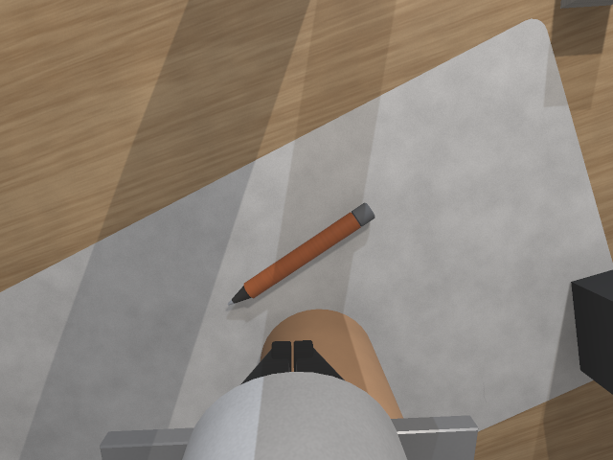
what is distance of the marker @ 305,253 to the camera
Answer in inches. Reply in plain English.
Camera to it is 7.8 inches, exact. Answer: I'll go with the given 7.8 inches.
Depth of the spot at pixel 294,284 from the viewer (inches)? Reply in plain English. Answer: The depth is 8.4 inches.
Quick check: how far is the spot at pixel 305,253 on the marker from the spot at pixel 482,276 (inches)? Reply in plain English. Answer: Straight line: 4.6 inches.
